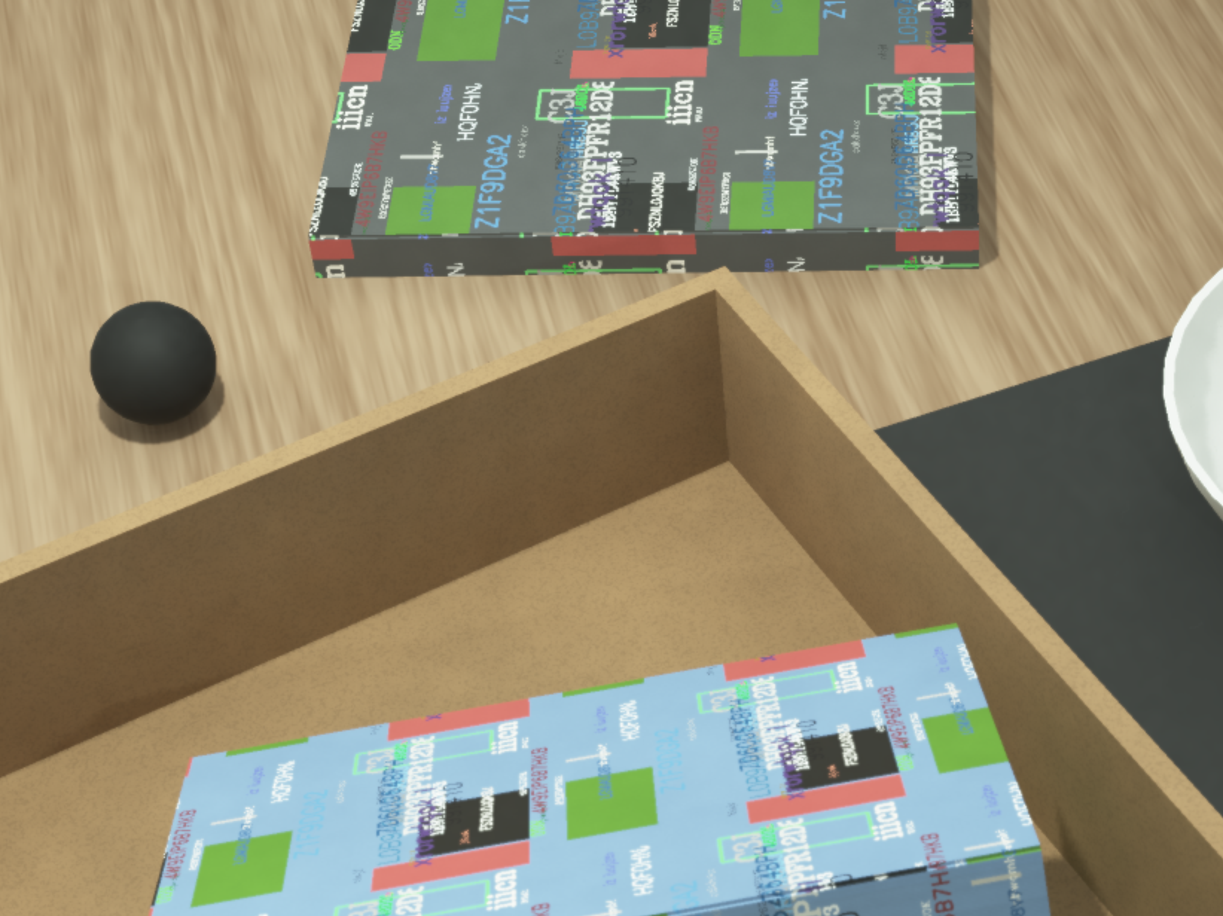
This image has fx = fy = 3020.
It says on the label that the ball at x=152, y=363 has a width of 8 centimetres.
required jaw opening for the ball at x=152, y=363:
8 centimetres
